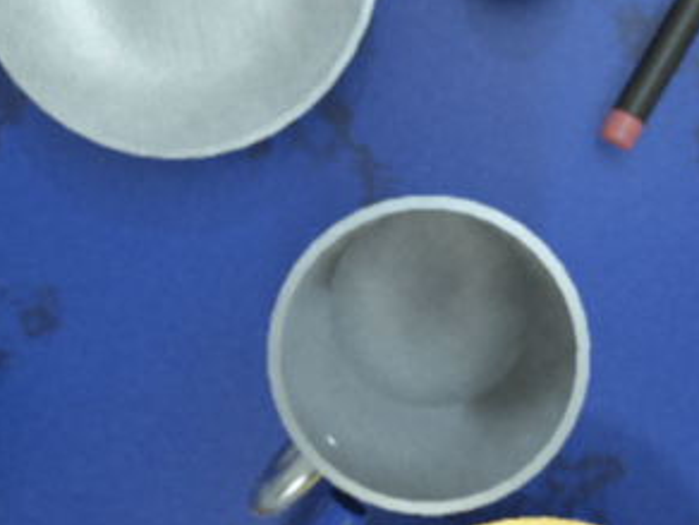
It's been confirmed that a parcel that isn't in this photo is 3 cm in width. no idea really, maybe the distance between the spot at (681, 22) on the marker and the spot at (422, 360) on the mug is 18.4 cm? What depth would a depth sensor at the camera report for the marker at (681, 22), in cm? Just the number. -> 27.5
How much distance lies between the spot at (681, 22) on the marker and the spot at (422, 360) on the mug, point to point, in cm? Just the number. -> 15.2
